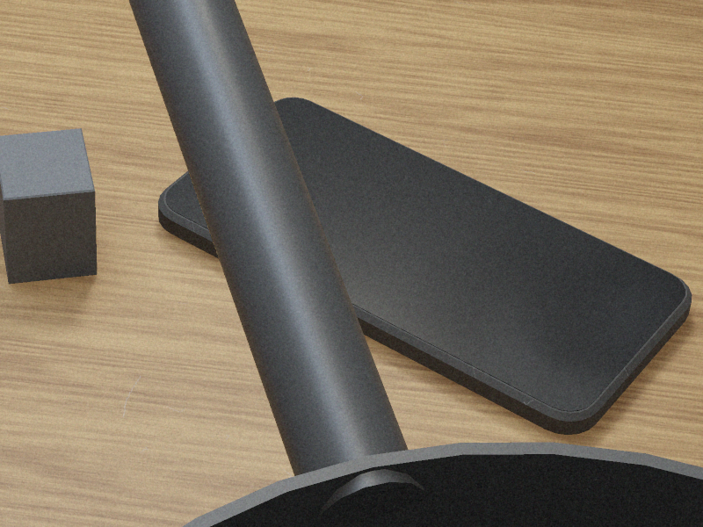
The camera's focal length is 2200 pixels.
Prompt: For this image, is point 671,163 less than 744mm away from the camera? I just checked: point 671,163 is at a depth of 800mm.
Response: no

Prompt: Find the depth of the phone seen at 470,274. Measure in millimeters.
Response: approx. 734mm

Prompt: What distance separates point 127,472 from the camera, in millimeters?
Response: approx. 673mm

